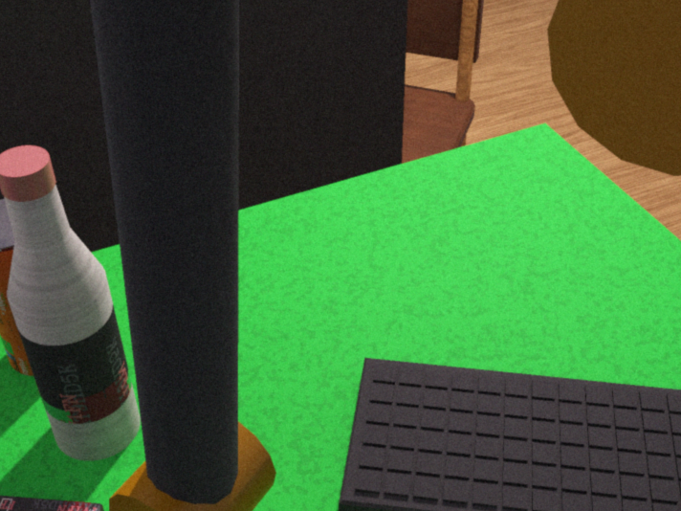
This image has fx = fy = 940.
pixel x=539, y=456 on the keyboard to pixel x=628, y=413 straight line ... 8 cm
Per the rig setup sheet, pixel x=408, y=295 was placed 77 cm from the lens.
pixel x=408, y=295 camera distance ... 77 cm
